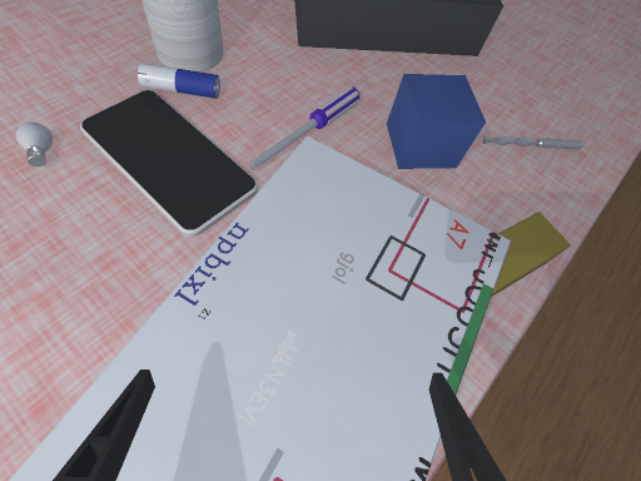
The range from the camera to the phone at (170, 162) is 31.3cm.
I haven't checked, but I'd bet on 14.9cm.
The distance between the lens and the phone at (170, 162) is 31.3cm.
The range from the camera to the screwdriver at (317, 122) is 35cm.
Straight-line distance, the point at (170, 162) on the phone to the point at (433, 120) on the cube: 21.4cm.
